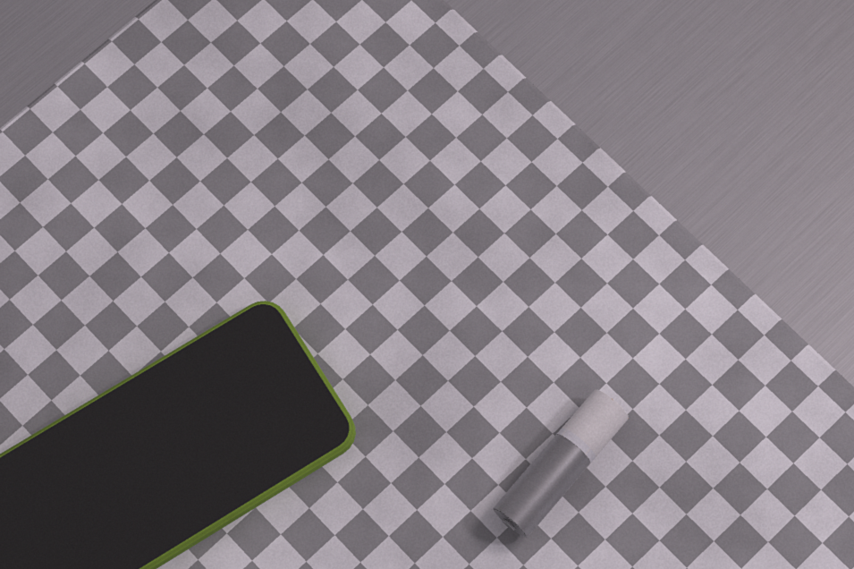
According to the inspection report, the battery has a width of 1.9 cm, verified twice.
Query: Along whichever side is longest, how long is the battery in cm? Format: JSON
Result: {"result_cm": 7.2}
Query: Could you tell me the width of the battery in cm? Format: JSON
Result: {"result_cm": 1.9}
